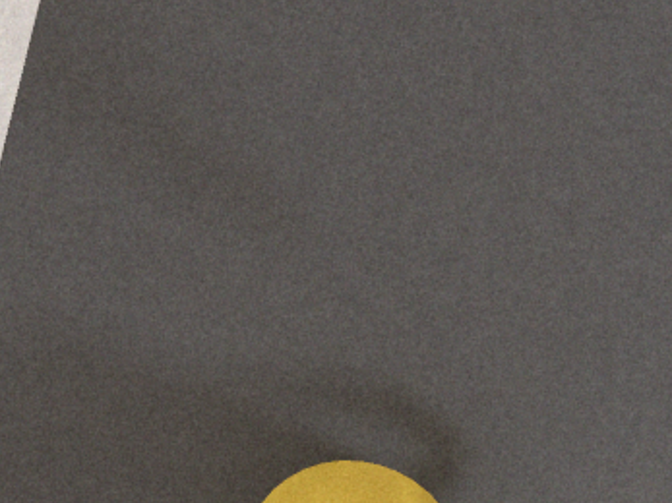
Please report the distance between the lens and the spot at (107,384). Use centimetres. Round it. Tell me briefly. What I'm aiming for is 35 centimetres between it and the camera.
Looks like 26 centimetres.

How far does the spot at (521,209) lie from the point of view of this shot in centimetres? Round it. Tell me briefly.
Around 23 centimetres.

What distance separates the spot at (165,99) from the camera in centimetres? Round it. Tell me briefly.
I'd estimate 25 centimetres.

